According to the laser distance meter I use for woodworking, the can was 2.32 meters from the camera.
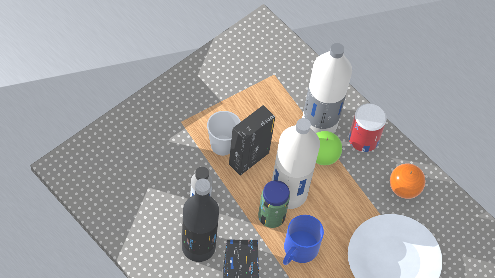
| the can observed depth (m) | 2.32 |
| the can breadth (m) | 0.07 |
